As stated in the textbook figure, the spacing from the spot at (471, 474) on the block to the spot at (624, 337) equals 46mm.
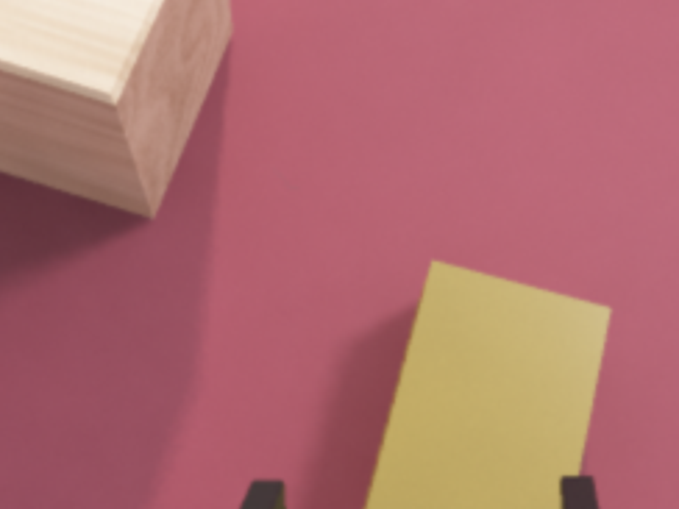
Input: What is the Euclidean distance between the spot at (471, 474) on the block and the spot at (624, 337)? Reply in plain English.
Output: Straight-line distance, the spot at (471, 474) on the block to the spot at (624, 337): 46mm.
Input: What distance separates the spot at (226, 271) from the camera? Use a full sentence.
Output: The depth of the spot at (226, 271) is 204mm.
